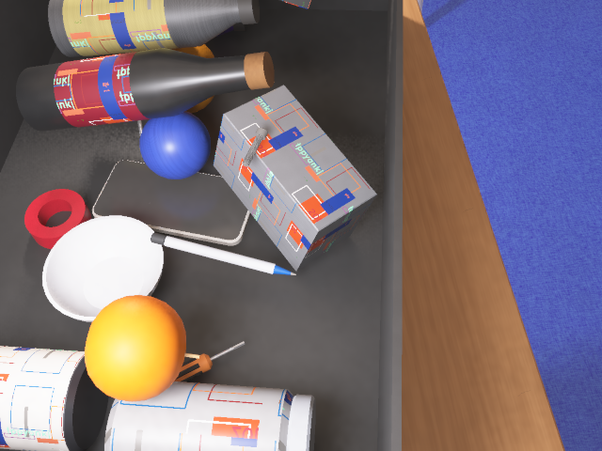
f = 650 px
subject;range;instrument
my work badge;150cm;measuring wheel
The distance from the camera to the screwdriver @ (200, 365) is 52.1cm.
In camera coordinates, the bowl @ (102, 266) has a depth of 58.9cm.
